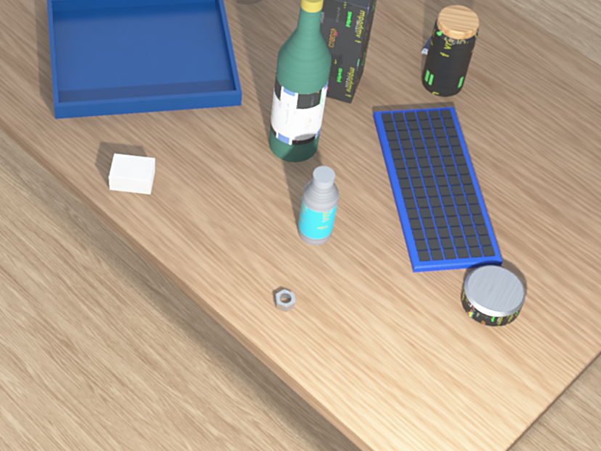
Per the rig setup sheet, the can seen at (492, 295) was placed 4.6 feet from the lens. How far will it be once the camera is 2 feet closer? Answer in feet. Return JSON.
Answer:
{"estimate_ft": 2.6}
